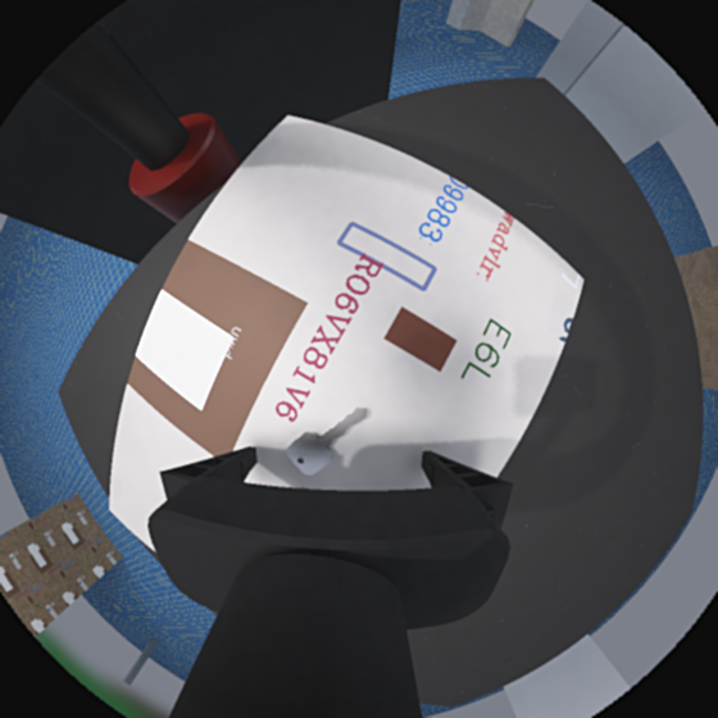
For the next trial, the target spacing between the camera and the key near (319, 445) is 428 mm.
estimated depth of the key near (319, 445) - 149 mm
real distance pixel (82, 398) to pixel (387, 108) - 377 mm
